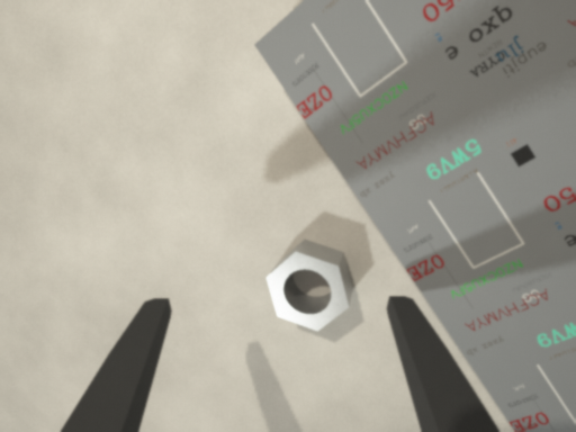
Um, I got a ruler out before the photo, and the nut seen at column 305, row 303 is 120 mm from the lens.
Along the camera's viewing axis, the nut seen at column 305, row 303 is 120 mm out.
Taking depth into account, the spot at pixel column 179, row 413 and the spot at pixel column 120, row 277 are 61 mm apart.
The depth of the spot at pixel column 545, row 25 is 79 mm.
